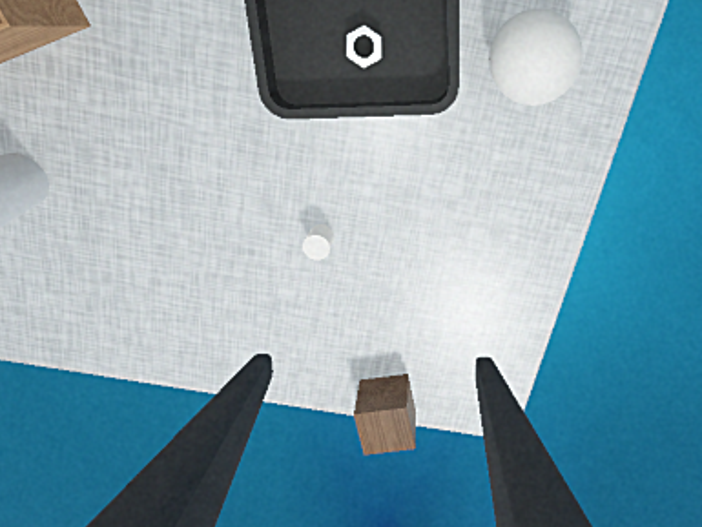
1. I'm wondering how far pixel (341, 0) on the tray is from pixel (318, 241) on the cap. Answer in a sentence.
Taking depth into account, pixel (318, 241) on the cap and pixel (341, 0) on the tray are 19.1cm apart.
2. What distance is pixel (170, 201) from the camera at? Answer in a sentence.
The range from the camera to pixel (170, 201) is 47.7cm.
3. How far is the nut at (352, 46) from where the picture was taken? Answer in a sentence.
The range from the camera to the nut at (352, 46) is 38.3cm.
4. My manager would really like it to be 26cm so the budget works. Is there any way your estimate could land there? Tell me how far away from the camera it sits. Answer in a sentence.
Measured from the camera, the nut at (352, 46) is 38.3cm away.
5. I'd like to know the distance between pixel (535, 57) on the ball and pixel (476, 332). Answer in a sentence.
Measured in 3D, the distance from pixel (535, 57) on the ball to pixel (476, 332) is 26.8cm.
